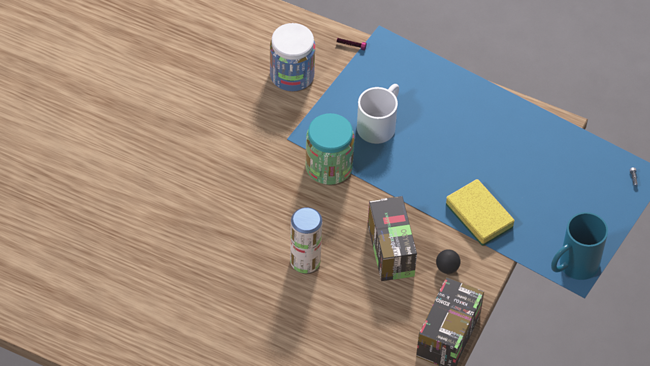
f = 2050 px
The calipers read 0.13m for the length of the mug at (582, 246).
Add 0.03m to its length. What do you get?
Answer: 0.16m
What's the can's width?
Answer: Around 0.06m
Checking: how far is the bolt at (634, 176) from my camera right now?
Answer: Around 4m
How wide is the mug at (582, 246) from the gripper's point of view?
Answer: Around 0.08m
